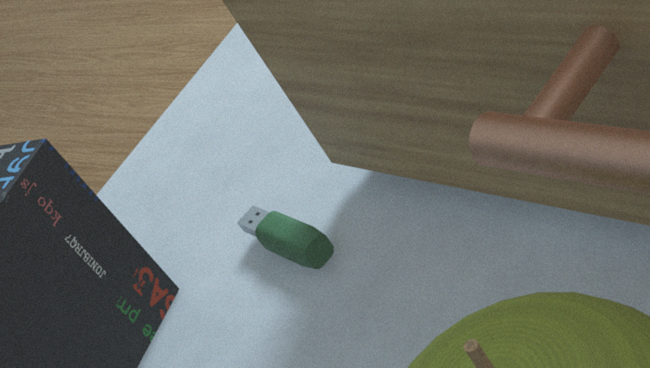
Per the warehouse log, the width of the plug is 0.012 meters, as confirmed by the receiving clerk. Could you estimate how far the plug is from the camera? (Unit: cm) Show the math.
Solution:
Physical size: about 1.2 cm, as given
Endpoints: (277, 253), (293, 219)
Apparent size = sqrt((293 - 277)^2 + (253 - 219)^2) = 38 px
Focal length: about 1030 px
Distance from the camera = focal length * physical size / apparent size = 1030 * 1.2 / 38 = 32.5 cm
